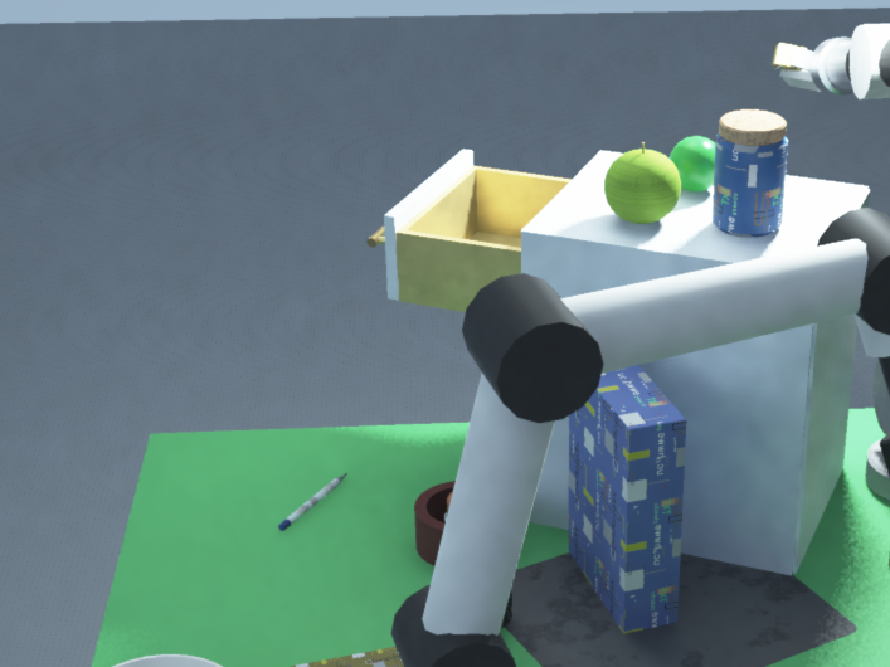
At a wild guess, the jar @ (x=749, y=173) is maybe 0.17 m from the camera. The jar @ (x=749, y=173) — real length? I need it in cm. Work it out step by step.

Depth ≈ 169.4 cm
Edges: (746, 237), (753, 110)
Span in pixels = √((753 - 746)² + (237 - 110)²) = 127 px
Focal length ≈ 1750 px
Real span = depth · span in pixels / focal length = 169.4 · 127 / 1750 = 12.3 cm
